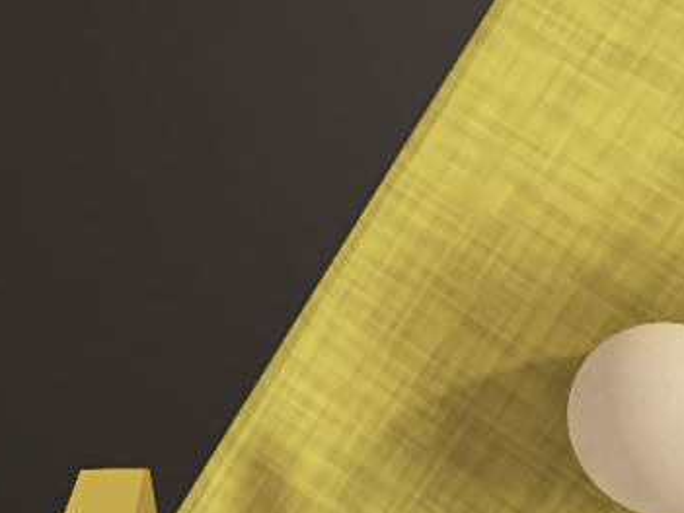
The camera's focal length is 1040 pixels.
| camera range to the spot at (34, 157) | 45.7 in |
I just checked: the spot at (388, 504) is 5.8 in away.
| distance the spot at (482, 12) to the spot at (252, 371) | 18.8 in |
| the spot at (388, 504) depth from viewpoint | 5.8 in |
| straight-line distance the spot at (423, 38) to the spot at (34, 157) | 19.2 in |
